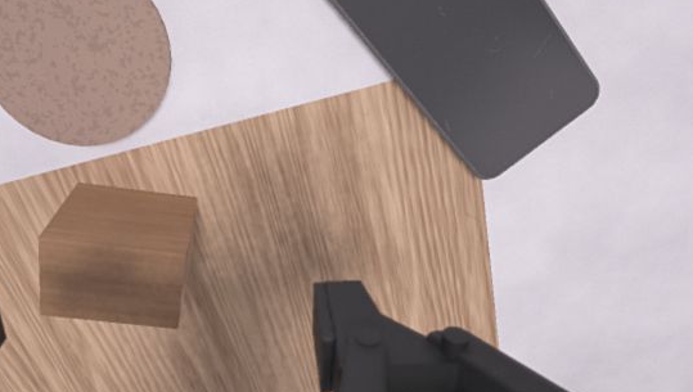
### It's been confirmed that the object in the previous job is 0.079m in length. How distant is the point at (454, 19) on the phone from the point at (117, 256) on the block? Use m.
0.184m

